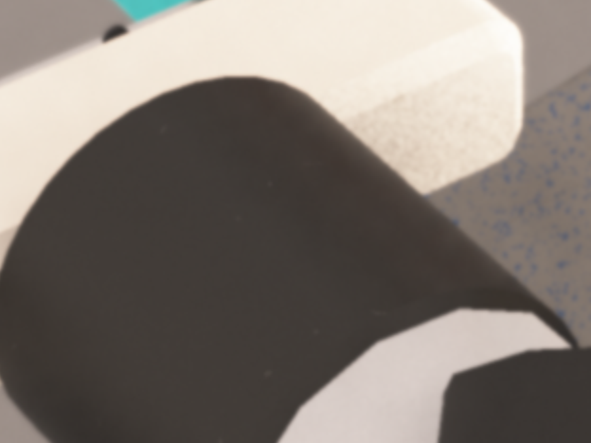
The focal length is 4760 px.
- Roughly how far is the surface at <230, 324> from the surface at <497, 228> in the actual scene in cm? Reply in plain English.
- I get 45.5 cm.
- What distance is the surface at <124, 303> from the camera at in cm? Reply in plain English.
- It's about 74.3 cm away.
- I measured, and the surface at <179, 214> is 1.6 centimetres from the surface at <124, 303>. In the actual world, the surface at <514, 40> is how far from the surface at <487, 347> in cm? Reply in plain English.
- It comes to 10.6 cm.
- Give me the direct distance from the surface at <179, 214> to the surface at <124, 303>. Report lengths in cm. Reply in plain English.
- 1.6 cm
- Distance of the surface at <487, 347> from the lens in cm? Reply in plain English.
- 69.8 cm from the camera.
